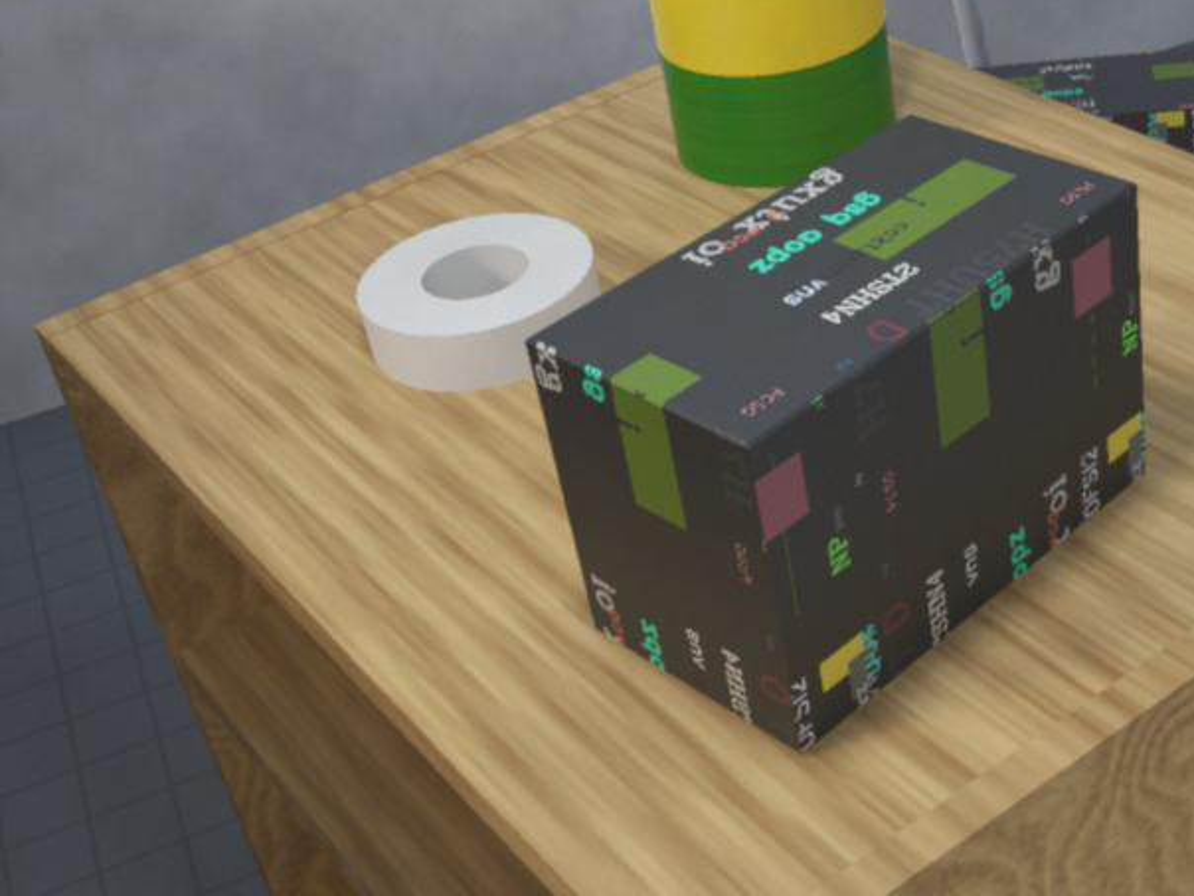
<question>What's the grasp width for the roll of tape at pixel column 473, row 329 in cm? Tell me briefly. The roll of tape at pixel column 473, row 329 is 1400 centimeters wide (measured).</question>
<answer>That 1400 centimeters doesn't fit this picture. I'd estimate 6.7 centimeters.</answer>
